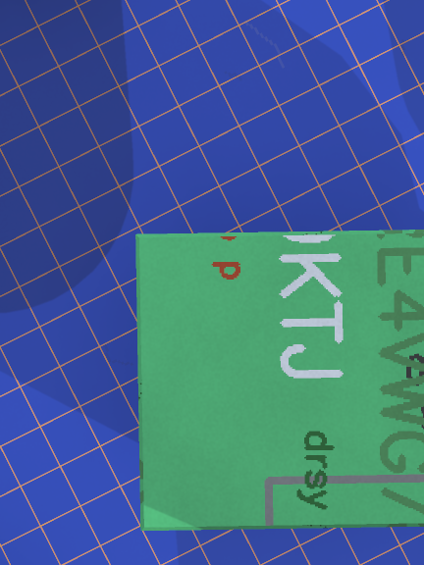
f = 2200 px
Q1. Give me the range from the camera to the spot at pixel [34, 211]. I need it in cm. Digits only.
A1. 65.8

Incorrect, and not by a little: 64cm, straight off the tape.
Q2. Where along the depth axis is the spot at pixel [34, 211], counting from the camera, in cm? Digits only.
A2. 64

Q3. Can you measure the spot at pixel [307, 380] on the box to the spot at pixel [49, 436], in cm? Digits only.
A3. 20.2

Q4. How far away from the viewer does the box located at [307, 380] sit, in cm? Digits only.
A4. 45.1

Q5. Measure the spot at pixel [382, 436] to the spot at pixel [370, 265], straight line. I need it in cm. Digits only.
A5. 3.5

